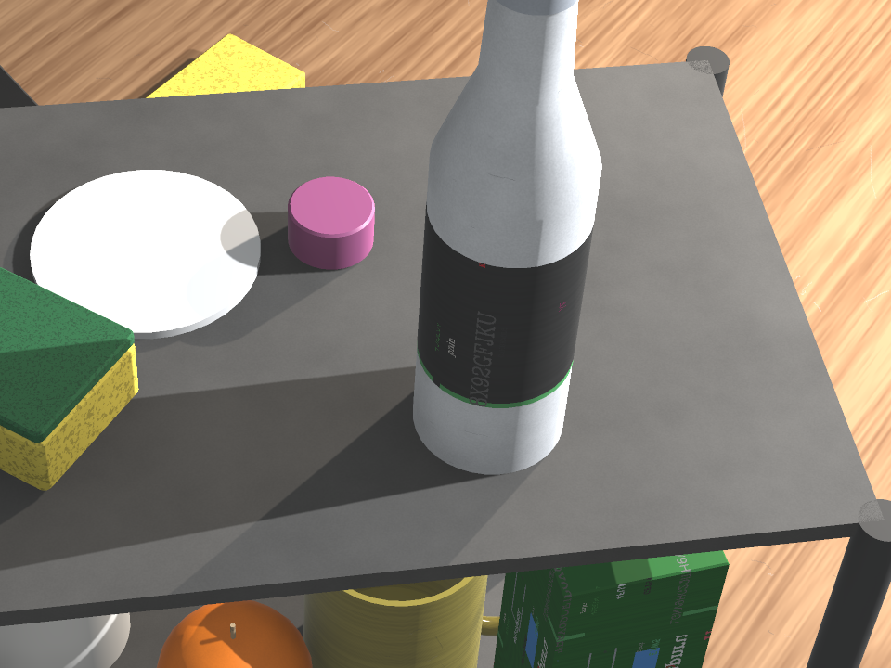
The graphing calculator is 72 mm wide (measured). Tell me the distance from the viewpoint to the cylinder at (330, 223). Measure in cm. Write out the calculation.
True size ≈ 3.6 cm
Opposite edges: (288, 223), (373, 223)
Apparent size = 373 - 288 = 85 px
Focal length ≈ 2040 px
Depth = focal length * true size / apparent size = 2040 * 3.6 / 85 = 86.4 cm
